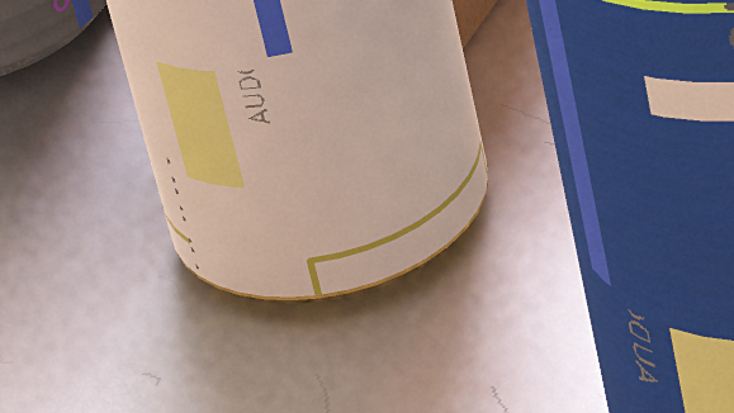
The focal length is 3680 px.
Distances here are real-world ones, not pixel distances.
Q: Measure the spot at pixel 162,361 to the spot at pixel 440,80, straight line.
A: ~0.087 metres.
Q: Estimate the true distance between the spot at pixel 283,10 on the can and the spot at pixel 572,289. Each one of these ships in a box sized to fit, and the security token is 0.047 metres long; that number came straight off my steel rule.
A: ~0.092 metres.
